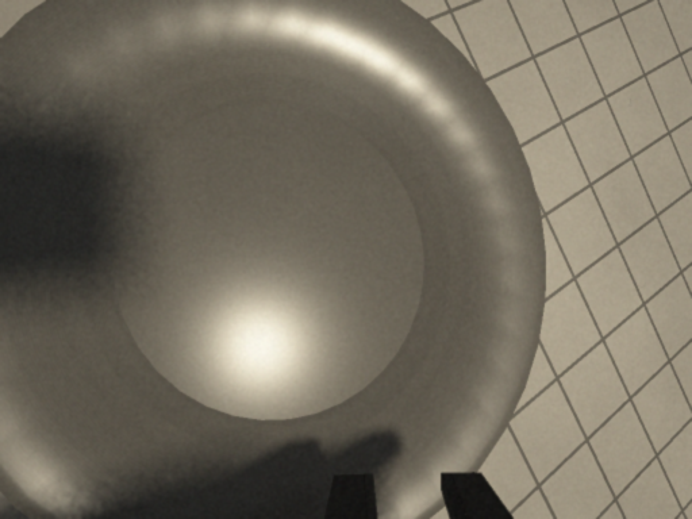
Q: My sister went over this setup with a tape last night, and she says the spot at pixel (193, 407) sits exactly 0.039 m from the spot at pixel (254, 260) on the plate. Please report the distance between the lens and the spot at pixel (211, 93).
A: about 0.124 m
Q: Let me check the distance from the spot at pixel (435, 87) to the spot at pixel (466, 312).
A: about 0.065 m
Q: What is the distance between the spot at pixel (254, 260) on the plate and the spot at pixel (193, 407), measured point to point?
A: 0.039 m
